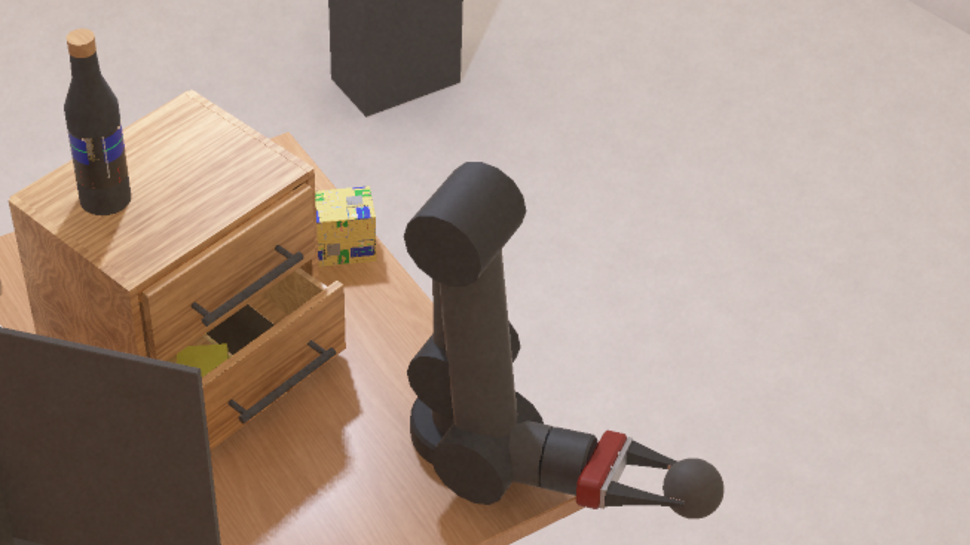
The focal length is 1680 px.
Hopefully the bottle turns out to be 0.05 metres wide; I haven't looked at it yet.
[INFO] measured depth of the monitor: 1.67 metres
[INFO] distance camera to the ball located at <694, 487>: 1.82 metres
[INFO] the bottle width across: 0.06 metres
